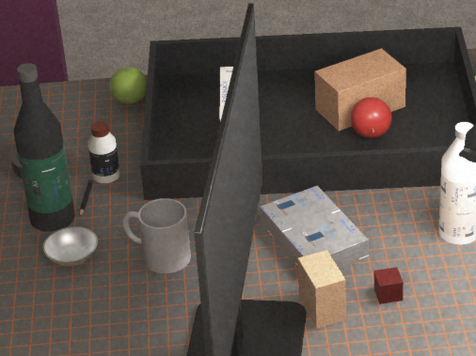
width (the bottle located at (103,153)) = 0.05 metres
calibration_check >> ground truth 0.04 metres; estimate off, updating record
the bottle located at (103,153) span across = 0.04 metres
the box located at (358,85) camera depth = 2.11 metres
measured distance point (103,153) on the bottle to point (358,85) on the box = 0.41 metres
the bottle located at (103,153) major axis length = 0.1 metres
